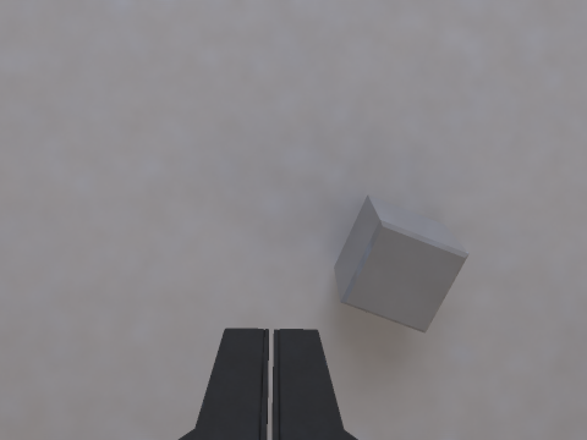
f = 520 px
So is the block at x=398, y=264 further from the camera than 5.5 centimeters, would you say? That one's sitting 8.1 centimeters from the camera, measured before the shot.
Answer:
yes
